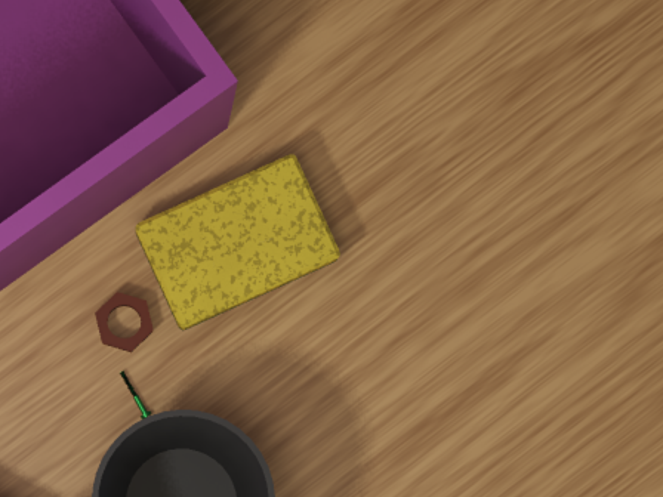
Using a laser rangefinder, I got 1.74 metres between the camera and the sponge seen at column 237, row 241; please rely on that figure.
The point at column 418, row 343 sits 1.76 metres from the camera.
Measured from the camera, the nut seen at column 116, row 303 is 1.75 metres away.
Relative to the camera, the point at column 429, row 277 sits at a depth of 1.76 metres.
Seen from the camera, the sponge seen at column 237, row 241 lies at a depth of 1.74 metres.
